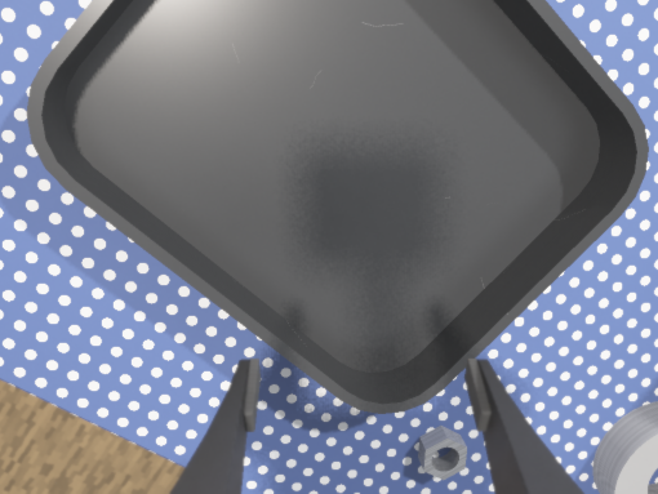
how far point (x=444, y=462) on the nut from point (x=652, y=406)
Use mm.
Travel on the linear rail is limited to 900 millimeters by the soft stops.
The distance is about 102 millimeters.
